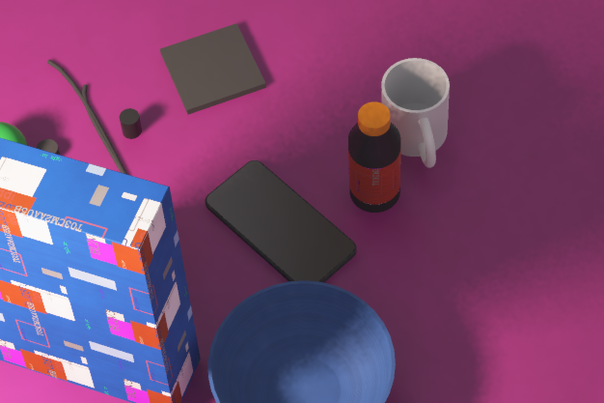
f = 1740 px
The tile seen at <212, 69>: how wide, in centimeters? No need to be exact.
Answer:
9 centimetres
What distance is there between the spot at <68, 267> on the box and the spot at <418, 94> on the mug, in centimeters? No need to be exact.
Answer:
roughly 48 centimetres
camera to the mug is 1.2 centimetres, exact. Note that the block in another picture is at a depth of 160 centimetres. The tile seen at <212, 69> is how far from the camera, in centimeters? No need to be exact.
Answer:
It's roughly 180 centimetres from the lens.
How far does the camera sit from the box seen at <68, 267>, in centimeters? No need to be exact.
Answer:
I'd say 141 centimetres.
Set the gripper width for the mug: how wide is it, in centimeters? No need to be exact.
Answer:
6 centimetres, roughly.
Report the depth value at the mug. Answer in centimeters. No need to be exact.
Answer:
Roughly 176 centimetres. The 1.2 centimetres figure must have the wrong number or unit.
